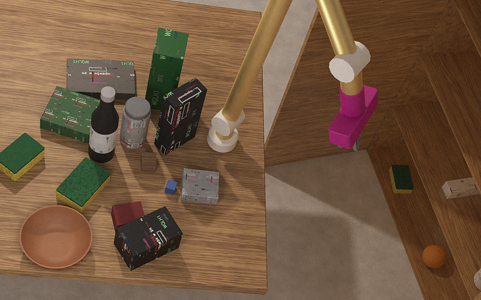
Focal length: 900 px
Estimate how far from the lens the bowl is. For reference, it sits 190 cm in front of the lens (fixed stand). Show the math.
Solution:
Distance = 190.0 cm (given)
There's nothing to calculate: the depth is 190.0 cm.
